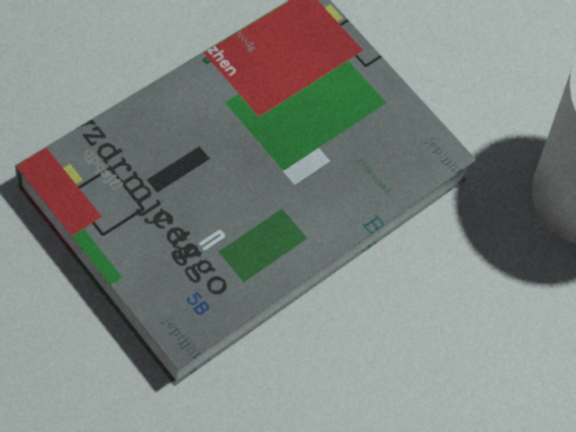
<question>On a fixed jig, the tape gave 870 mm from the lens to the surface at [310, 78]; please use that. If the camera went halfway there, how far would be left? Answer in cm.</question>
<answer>43.5 cm</answer>
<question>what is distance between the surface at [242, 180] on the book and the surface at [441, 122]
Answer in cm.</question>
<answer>13.2 cm</answer>
